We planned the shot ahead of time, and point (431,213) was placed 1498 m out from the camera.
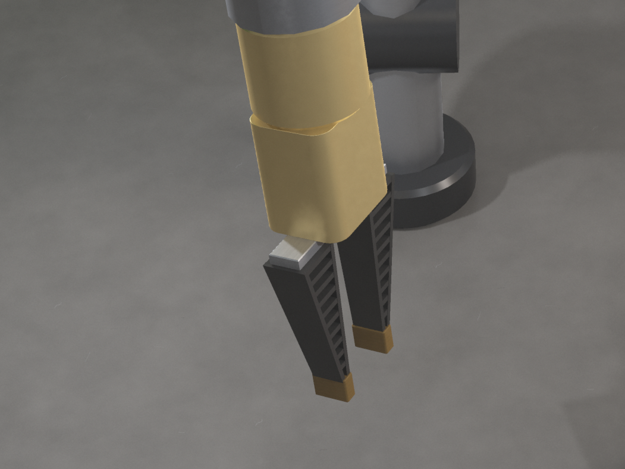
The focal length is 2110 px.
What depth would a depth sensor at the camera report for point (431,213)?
I think there's been a mix-up: it looks like 1498 mm, not 1498 m.
